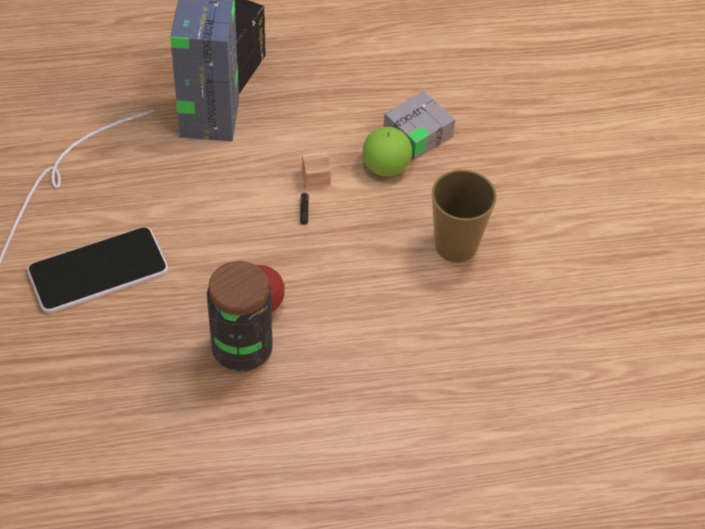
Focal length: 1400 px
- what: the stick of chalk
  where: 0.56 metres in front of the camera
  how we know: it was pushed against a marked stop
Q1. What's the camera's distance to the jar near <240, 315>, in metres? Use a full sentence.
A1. The distance between the lens and the jar near <240, 315> is 1.55 metres.

